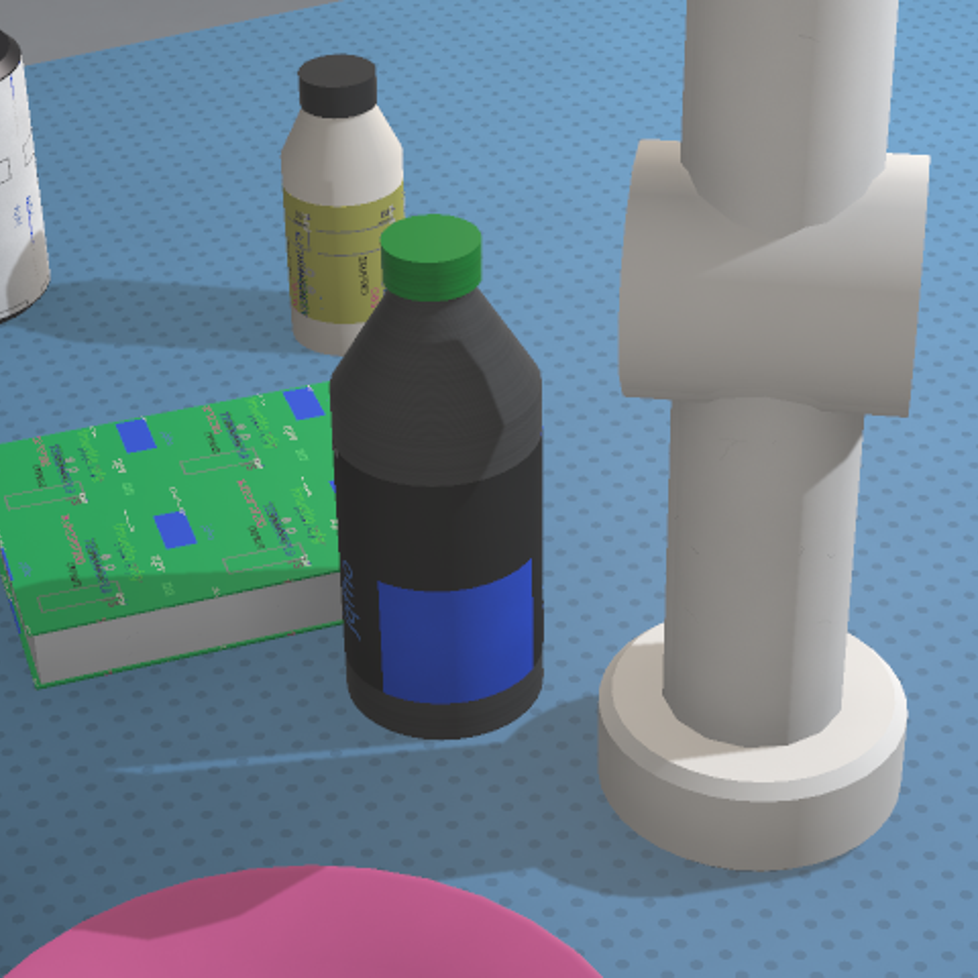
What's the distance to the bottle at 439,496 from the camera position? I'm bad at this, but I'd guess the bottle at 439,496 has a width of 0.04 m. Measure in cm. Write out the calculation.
Actual size ~ 6.3 cm
Edge pixels: (334, 478), (539, 474)
Size in pixels = sqrt((539 - 334)**2 + (478 - 474)**2) = 205 px
Focal length ~ 2530 px
Distance from the camera = focal length * actual size / size in pixels = 2530 * 6.3 / 205 = 77.8 cm
